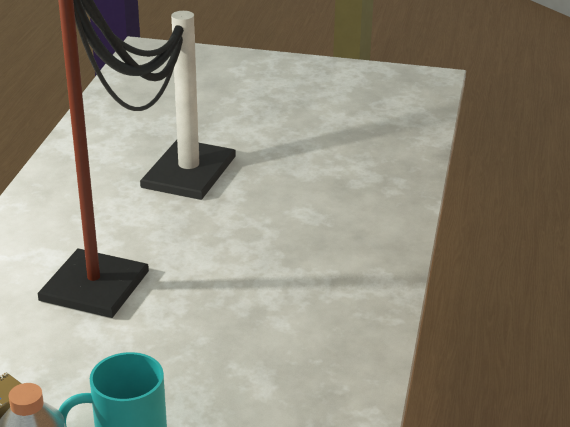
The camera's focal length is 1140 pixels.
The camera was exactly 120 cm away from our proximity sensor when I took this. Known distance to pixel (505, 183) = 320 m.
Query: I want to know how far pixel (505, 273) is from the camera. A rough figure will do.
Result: roughly 287 cm
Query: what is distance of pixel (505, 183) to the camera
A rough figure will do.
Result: 320 m can't be right. It looks like about 324 cm.
